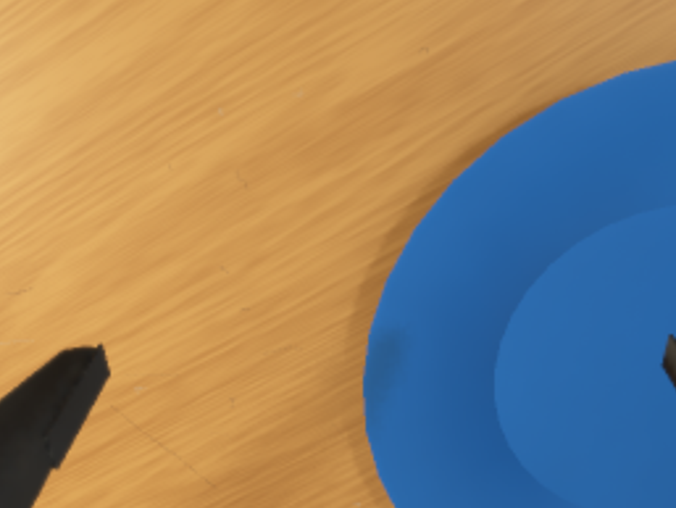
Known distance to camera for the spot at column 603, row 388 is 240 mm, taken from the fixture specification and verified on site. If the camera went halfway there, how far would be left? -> That would be 120 mm.
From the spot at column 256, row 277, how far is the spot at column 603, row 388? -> I get 131 mm.
